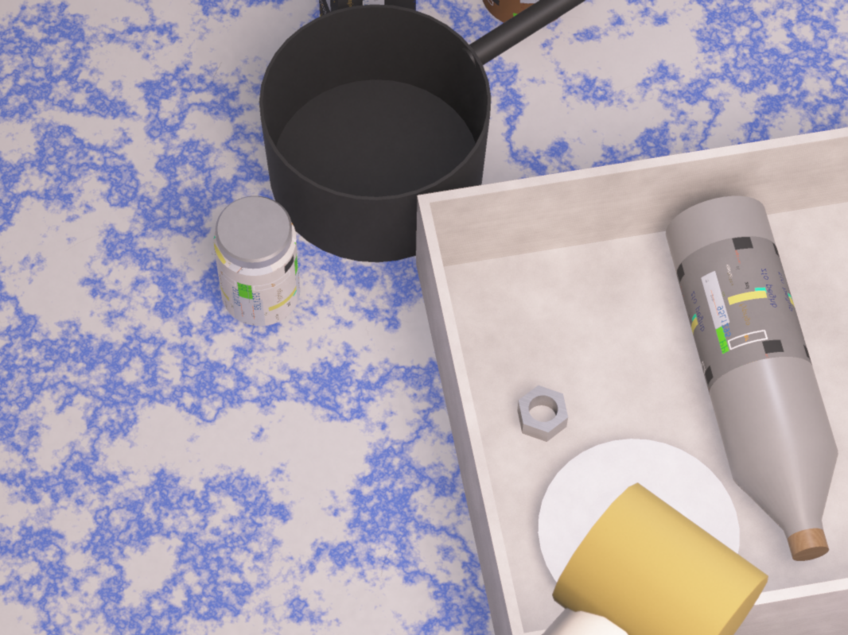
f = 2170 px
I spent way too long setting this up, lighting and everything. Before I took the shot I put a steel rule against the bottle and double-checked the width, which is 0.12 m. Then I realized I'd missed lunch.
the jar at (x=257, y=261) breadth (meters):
0.09
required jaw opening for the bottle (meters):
0.12
